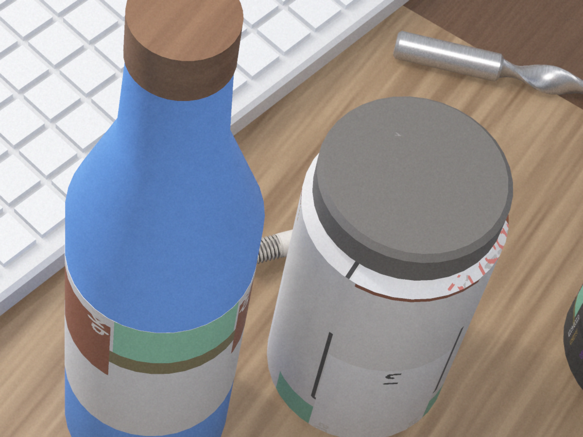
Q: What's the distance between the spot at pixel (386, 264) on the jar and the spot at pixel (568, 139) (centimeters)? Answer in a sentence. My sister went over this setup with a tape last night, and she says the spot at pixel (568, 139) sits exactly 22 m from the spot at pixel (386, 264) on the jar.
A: Roughly 21.6 cm. The 22 m figure must have the wrong number or unit.
